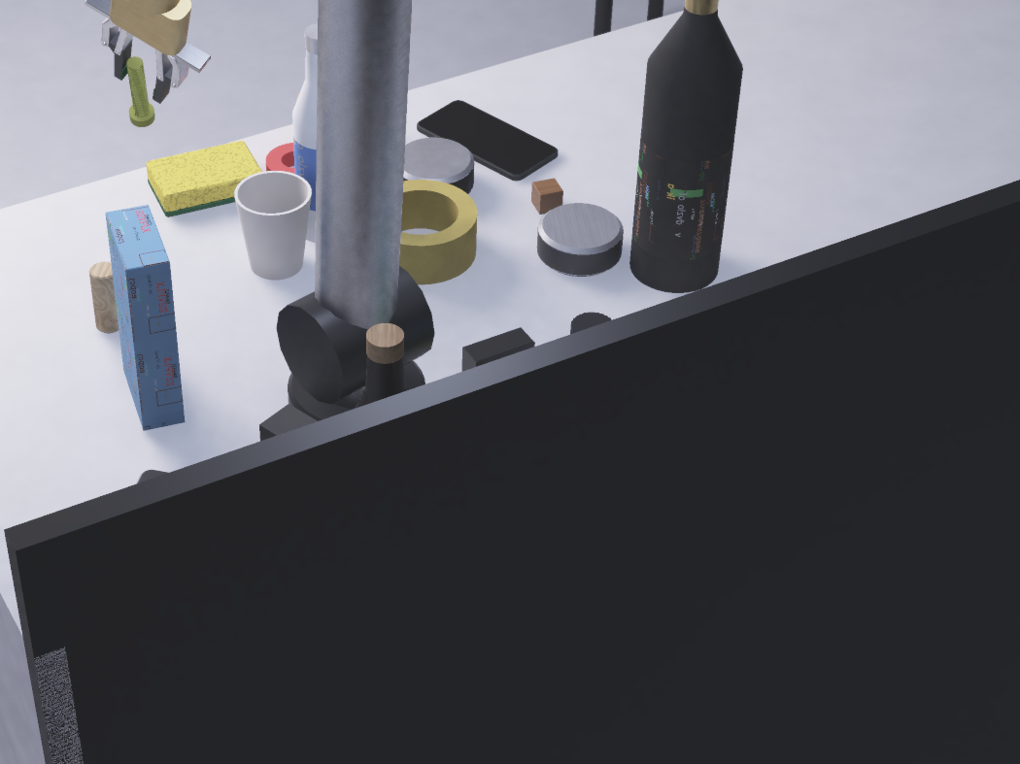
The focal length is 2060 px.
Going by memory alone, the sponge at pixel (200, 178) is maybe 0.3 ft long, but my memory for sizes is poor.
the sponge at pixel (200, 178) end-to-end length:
0.4 ft
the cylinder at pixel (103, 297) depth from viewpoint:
6.5 ft
